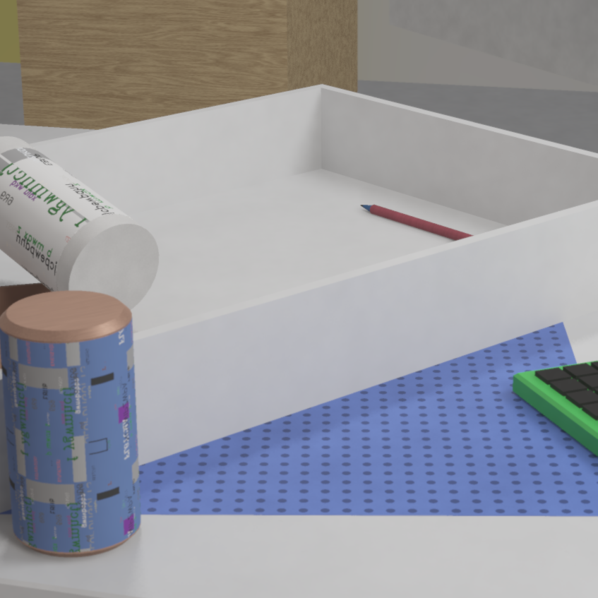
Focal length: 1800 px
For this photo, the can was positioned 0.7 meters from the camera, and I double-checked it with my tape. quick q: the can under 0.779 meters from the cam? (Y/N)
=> Y
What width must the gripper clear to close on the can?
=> 0.052 meters
